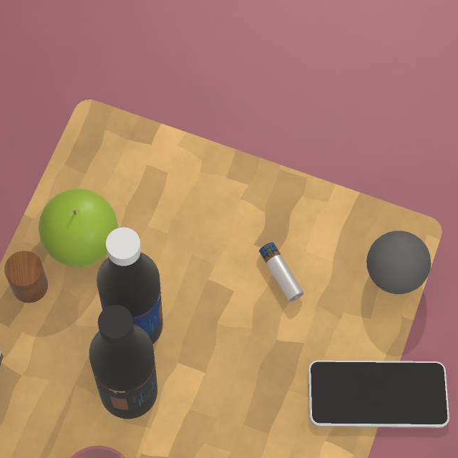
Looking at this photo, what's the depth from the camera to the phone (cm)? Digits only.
120.3

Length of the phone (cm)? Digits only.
14.2

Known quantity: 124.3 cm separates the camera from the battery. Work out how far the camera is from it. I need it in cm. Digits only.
124.3

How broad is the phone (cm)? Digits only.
6.8

